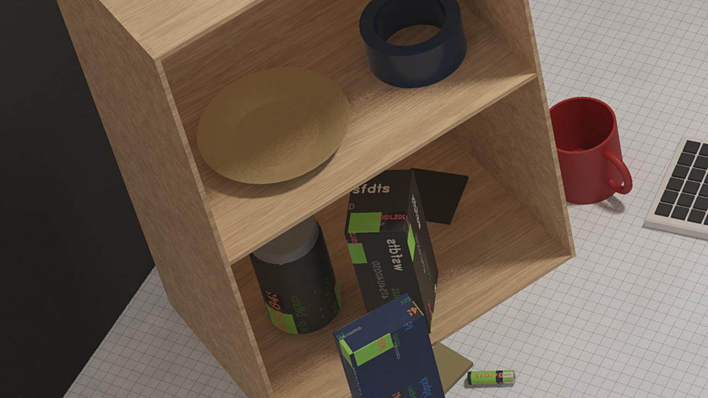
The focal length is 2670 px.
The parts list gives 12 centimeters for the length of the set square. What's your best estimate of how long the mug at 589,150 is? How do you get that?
Distance from the camera ≈ 298.6 cm
Edges: (581, 97), (601, 201)
Size in pixels = √((601 - 581)² + (201 - 97)²) = 106 px
True size = distance from the camera × size in pixels / focal length = 298.6 × 106 / 2670 = 11.9 cm
